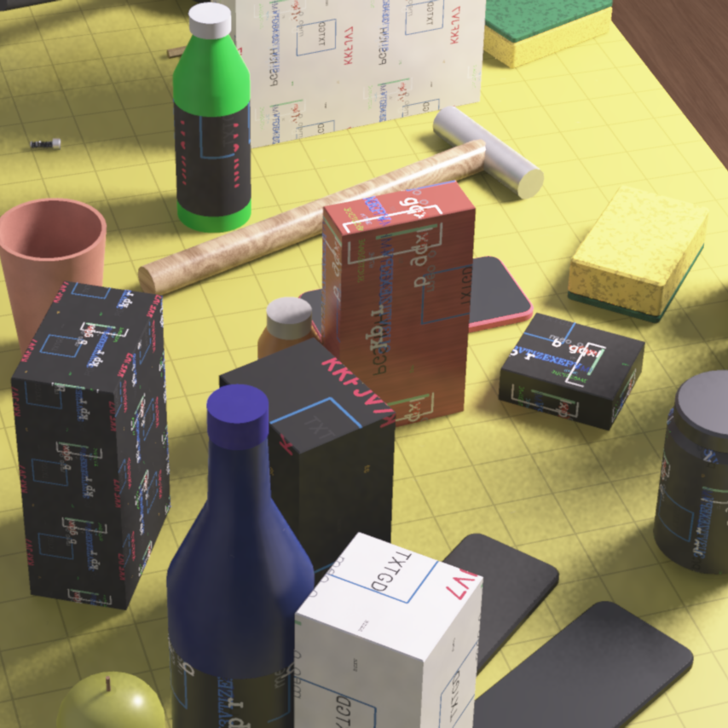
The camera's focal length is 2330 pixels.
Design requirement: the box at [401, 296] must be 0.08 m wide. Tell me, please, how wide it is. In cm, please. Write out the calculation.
Depth ≈ 153.9 cm
Endpoints: (321, 302), (469, 304)
Apparent size = √((469 − 321)² + (304 − 302)²) = 148 px
Physical size = depth × apparent size / focal length = 153.9 × 148 / 2330 = 9.8 cm
